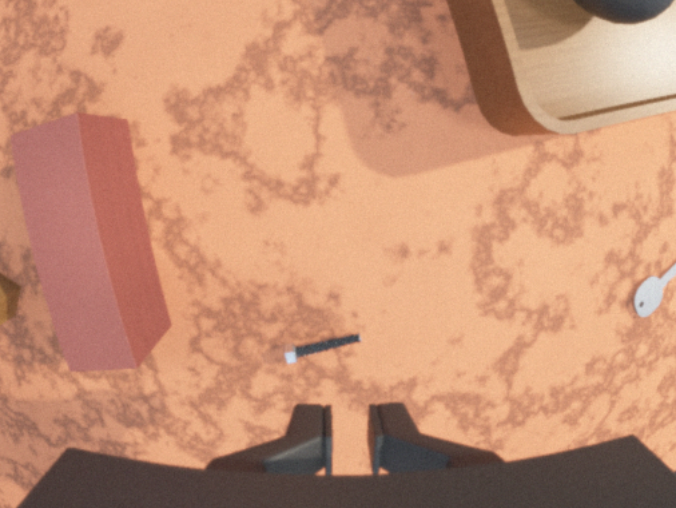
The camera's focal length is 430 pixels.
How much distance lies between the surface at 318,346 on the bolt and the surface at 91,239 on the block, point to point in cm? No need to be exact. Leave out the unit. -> 11
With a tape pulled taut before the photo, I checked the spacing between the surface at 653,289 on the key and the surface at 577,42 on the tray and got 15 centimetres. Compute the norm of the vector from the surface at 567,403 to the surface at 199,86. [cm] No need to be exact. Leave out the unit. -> 27
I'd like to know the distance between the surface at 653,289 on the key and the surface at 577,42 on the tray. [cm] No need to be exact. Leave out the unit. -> 15
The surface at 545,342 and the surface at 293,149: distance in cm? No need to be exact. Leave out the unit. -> 17
